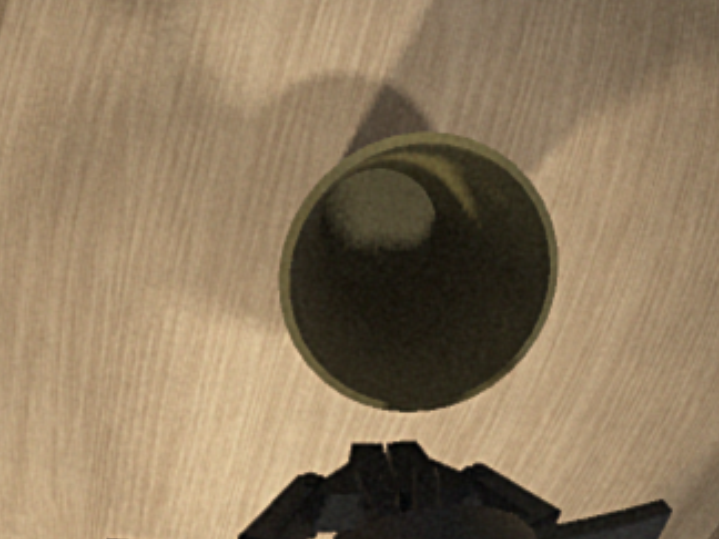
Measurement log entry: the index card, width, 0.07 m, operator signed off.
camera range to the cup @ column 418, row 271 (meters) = 0.232
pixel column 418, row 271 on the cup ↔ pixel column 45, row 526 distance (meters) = 0.294
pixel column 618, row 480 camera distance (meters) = 0.299
